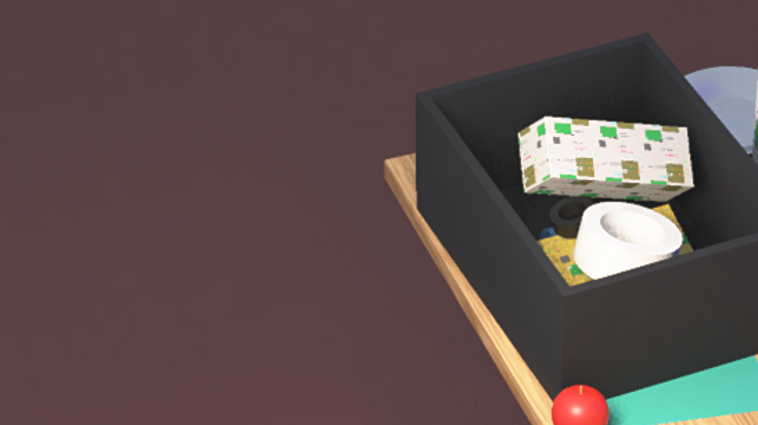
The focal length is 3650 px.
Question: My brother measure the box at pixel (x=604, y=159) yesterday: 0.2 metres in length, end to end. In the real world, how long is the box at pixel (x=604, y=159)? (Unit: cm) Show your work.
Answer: Actual size ≈ 20.0 cm (from the question)
There's nothing to calculate: the length is 20.0 cm.
